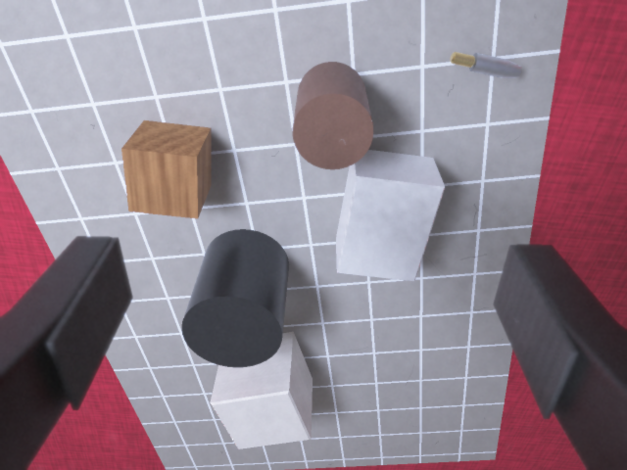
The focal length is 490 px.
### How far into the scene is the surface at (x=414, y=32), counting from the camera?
Roughly 23.3 centimetres.

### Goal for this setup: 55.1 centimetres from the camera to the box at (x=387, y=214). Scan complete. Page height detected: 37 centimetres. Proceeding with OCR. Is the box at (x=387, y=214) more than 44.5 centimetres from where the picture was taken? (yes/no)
no

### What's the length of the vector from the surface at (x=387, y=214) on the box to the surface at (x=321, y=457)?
Straight line: 28.1 centimetres.

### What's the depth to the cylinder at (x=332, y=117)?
20.9 centimetres or so.

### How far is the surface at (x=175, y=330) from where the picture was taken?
That's 35 centimetres.

